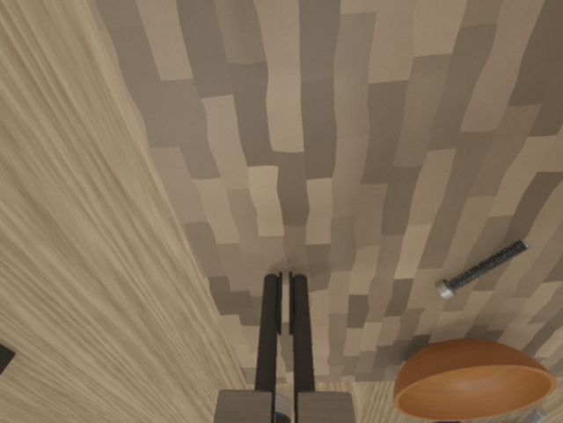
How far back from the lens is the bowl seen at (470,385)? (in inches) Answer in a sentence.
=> The camera is 8.3 inches from the bowl seen at (470,385).
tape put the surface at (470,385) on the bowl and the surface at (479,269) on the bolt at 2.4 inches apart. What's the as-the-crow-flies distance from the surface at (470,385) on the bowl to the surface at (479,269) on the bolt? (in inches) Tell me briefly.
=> 2.4 inches
